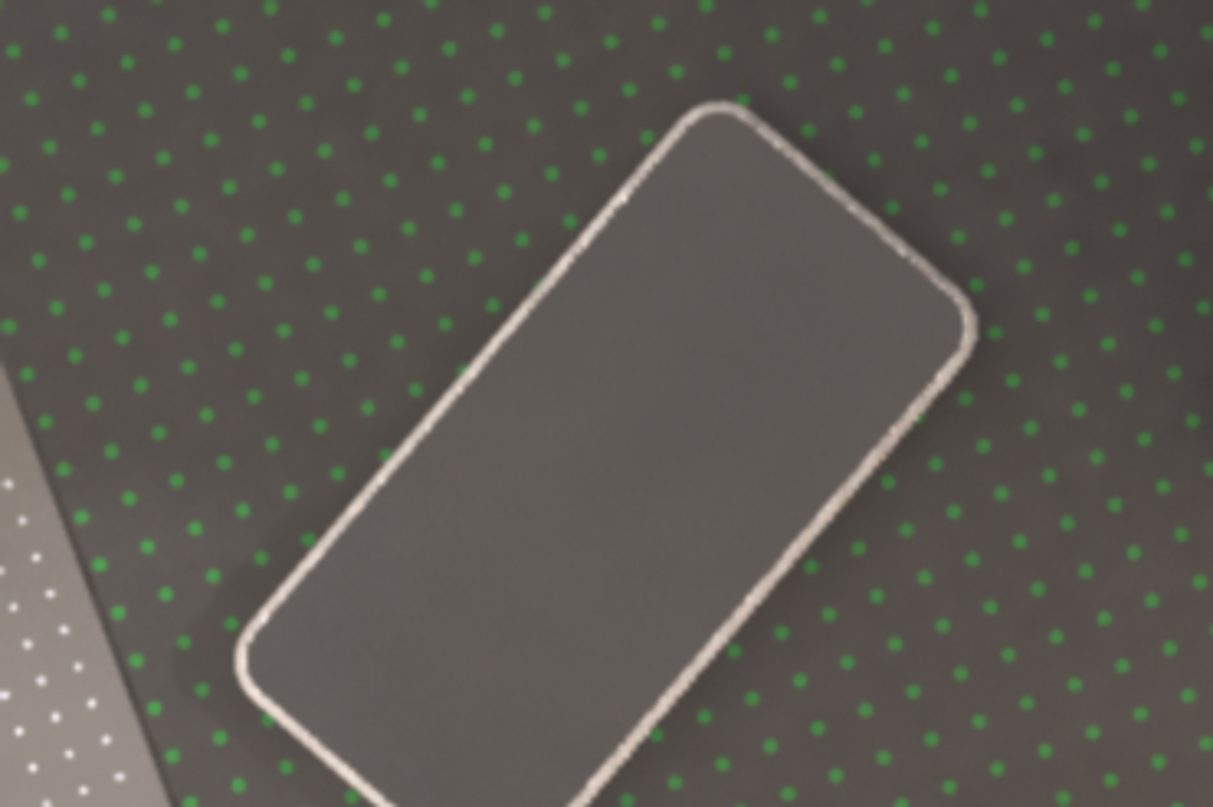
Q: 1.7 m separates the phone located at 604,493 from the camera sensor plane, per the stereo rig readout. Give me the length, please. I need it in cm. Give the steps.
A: Depth ~ 170.0 cm, as given
Edges: (356, 787), (854, 203)
Size in the image = sqrt((854 - 356)**2 + (787 - 203)**2) = 768 px
Focal length ~ 6970 px
Physical size = depth * size in the image / focal length = 170.0 * 768 / 6970 = 18.7 cm
